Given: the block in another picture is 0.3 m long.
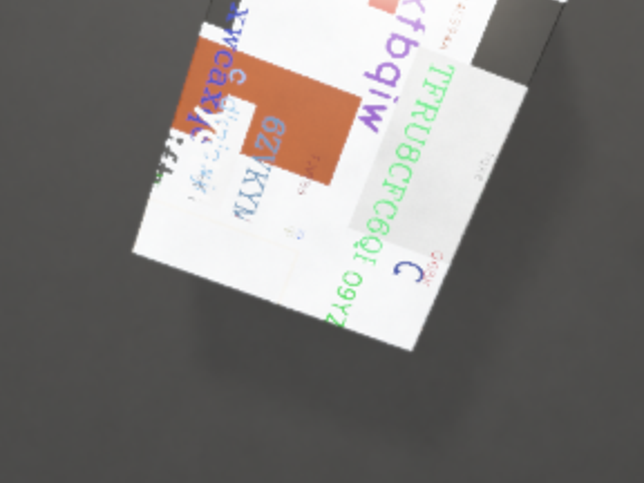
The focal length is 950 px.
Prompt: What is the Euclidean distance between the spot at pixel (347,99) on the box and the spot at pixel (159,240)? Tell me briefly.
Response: Looks like 0.093 m.

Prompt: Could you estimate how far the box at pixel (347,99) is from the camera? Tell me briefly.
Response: Around 0.344 m.

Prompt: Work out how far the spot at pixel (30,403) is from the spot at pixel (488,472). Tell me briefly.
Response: Around 0.245 m, point to point.

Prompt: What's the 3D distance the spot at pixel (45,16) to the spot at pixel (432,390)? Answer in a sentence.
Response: It comes to 0.26 m.

